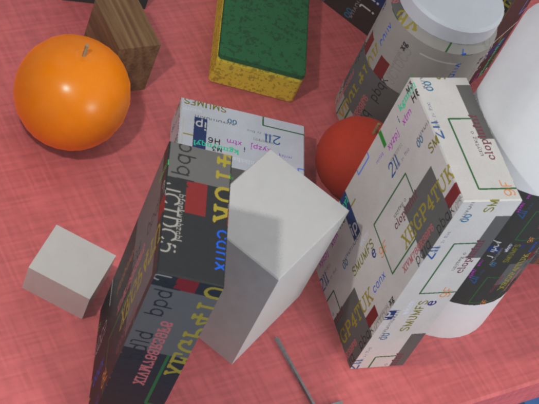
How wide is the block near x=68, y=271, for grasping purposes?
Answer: 4.5 centimeters.
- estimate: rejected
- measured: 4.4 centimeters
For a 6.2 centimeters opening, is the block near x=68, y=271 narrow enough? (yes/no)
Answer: Yes.
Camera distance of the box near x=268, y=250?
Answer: 84.6 centimeters.
